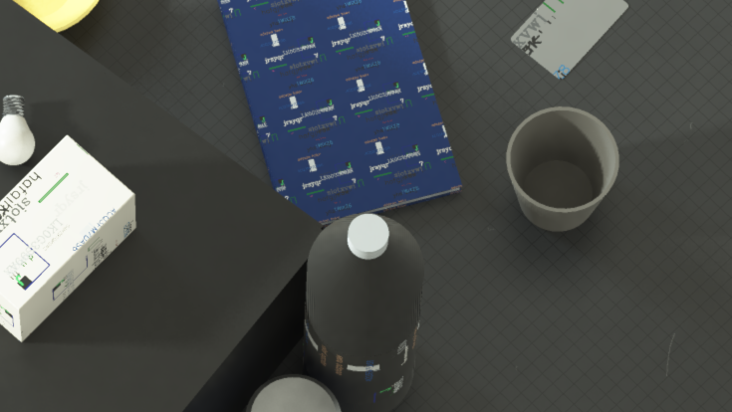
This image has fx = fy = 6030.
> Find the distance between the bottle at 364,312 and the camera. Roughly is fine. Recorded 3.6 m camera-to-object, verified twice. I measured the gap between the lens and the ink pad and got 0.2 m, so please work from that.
3.6 m
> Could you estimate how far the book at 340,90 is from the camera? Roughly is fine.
3.8 m
